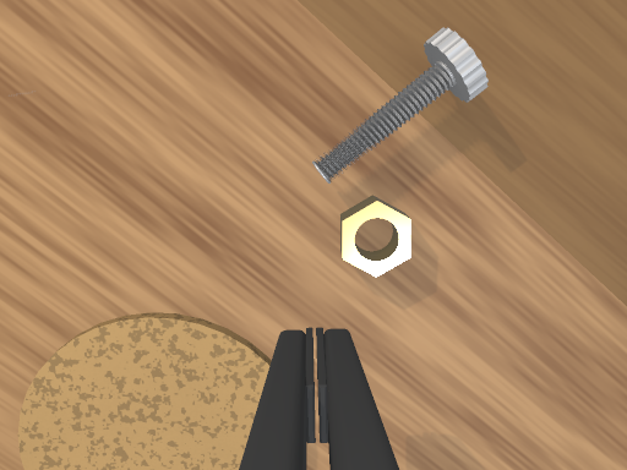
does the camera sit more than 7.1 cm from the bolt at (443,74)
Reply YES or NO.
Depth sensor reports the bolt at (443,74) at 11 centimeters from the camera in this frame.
YES
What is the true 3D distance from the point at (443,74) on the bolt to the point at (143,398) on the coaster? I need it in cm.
11.4 cm
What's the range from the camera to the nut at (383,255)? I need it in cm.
12.5 cm
